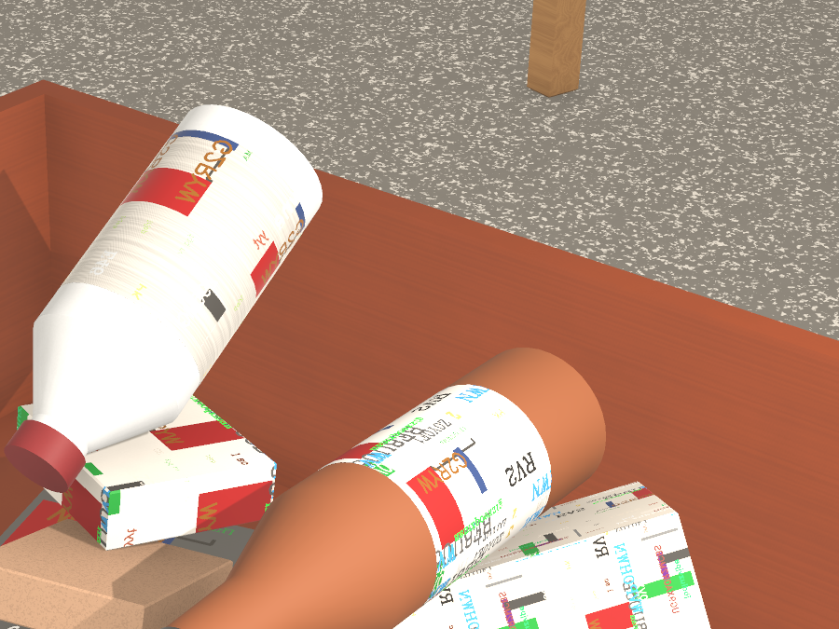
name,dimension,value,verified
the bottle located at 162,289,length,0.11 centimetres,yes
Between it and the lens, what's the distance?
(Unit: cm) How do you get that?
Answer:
0.11 centimetres can't be right, so I'll go by the picture.
Actual span: about 17.6 cm
Edge pixels: (29, 479), (272, 128)
Span in the image = sqrt((272 - 29)^2 + (479 - 128)^2) = 427 px
Focal length: about 2110 px
Depth = focal length * actual span / span in the image = 2110 * 17.6 / 427 = 87.0 cm
